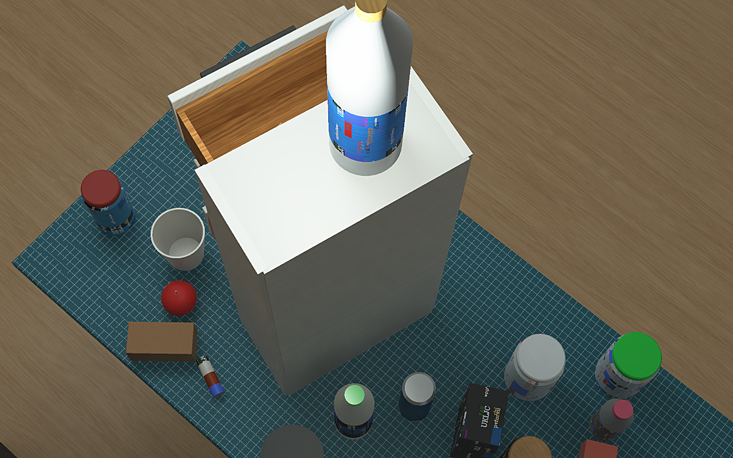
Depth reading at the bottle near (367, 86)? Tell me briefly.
It's about 1.123 m away.
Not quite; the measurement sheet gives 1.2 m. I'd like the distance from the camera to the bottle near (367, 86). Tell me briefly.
It's 1.2 m away.
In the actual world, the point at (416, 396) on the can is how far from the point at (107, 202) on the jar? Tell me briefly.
I get 0.637 m.
